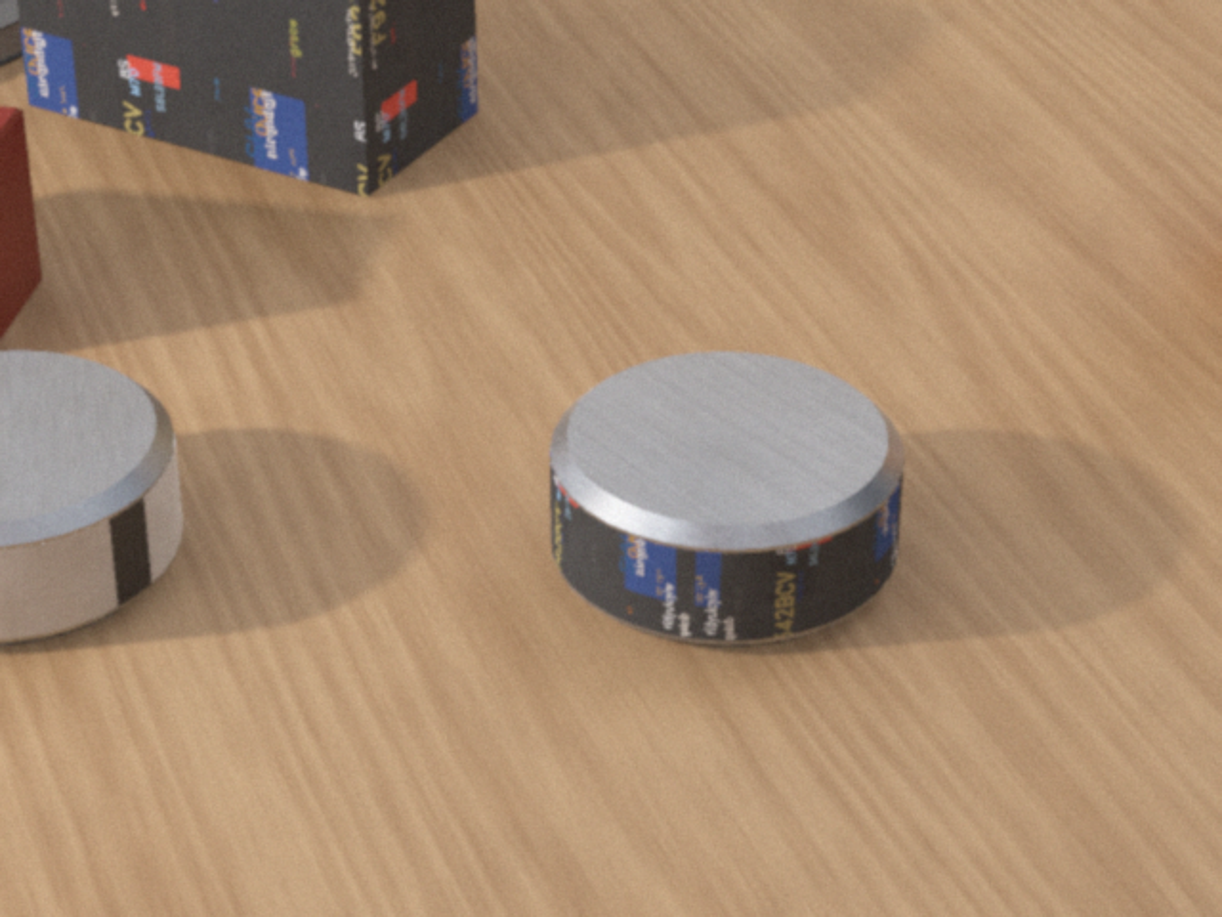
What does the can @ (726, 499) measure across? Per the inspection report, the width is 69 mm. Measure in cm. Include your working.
Physical size ≈ 6.9 cm (from the question)
So the width is 6.9 cm.
